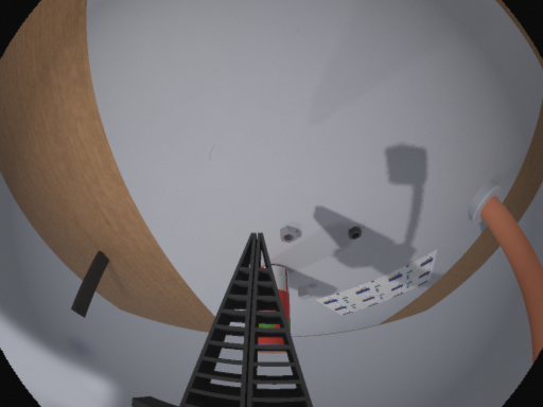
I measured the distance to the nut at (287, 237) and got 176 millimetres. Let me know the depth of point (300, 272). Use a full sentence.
In camera coordinates, point (300, 272) has a depth of 229 millimetres.

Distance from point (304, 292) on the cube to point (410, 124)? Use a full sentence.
A straight line from point (304, 292) on the cube to point (410, 124) would be 237 millimetres long.

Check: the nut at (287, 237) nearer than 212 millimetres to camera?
yes

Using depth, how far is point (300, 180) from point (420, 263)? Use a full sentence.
The direct distance between point (300, 180) and point (420, 263) works out to 266 millimetres.

